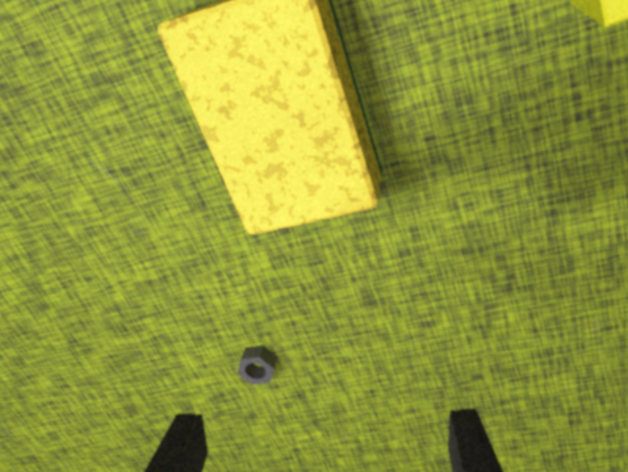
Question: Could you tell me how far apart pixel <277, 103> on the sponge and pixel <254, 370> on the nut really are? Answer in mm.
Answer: 175 mm

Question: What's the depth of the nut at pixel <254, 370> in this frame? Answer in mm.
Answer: 333 mm

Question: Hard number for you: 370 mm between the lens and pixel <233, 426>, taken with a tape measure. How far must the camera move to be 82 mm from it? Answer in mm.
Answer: 288 mm

